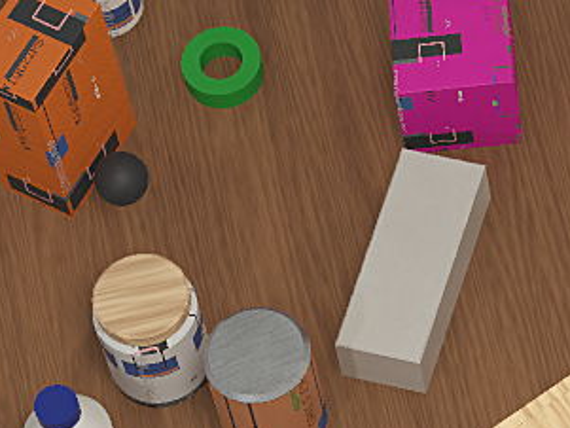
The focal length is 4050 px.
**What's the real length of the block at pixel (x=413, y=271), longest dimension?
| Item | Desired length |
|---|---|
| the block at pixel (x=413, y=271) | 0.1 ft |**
0.6 ft

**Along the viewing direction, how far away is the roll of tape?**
9.8 ft

